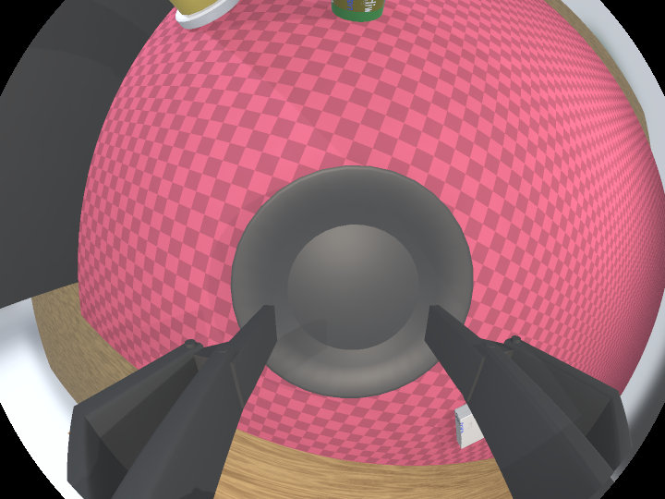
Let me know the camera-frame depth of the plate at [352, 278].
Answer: 17.6 centimetres
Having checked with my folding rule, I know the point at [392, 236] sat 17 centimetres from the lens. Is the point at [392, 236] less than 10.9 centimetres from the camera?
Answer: No
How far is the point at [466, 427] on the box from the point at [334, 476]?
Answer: 41.3 centimetres
